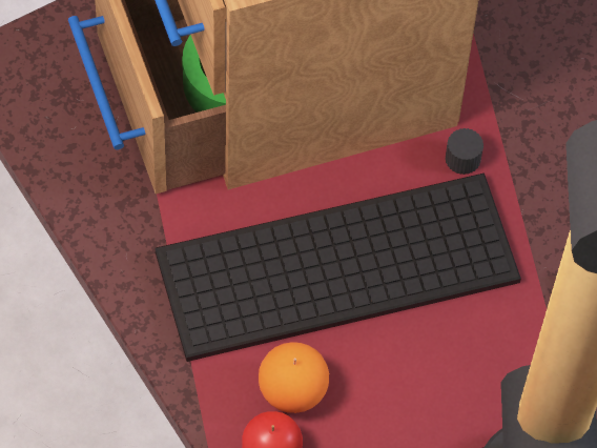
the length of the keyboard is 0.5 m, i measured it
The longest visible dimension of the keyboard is 0.5 m.
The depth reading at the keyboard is 3.9 m.
